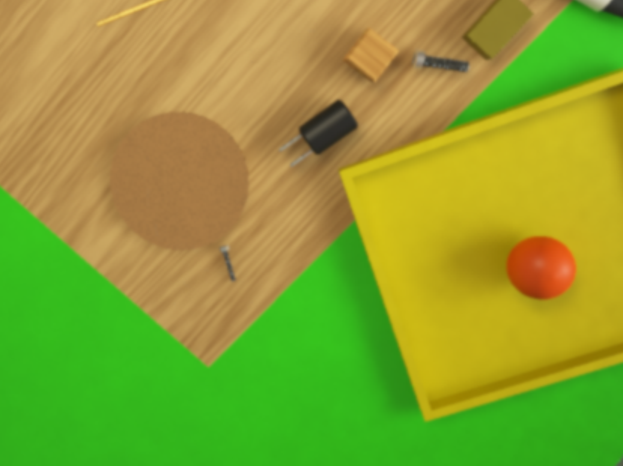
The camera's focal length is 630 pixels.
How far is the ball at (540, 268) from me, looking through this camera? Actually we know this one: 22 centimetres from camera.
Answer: 22 centimetres.
